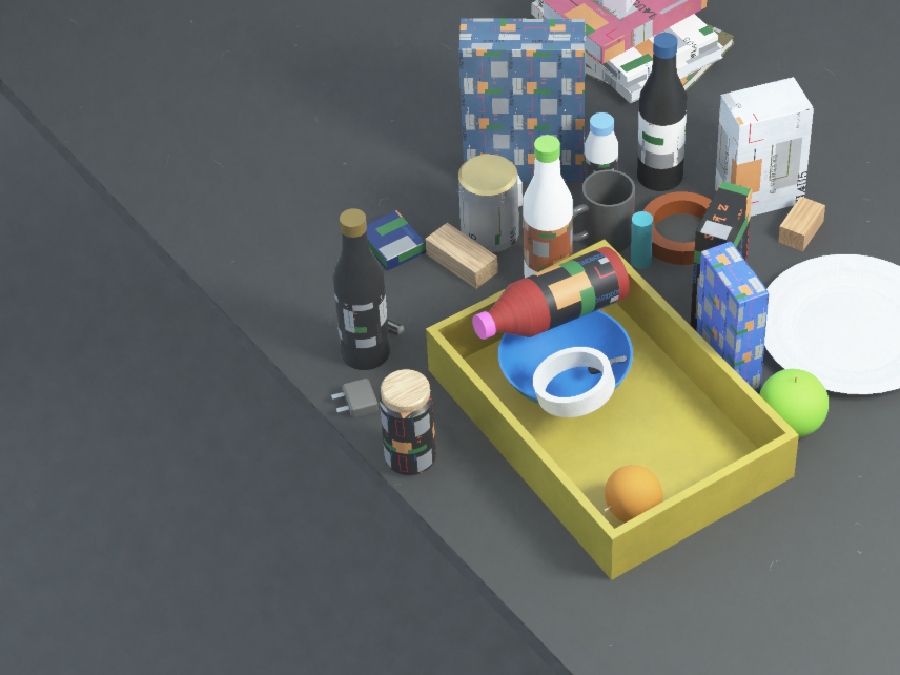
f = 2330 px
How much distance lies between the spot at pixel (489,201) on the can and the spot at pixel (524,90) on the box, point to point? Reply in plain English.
Straight-line distance, the spot at pixel (489,201) on the can to the spot at pixel (524,90) on the box: 0.15 meters.
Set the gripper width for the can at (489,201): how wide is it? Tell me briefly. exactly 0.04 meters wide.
Edge to edge, the can at (489,201) spans 0.04 meters.
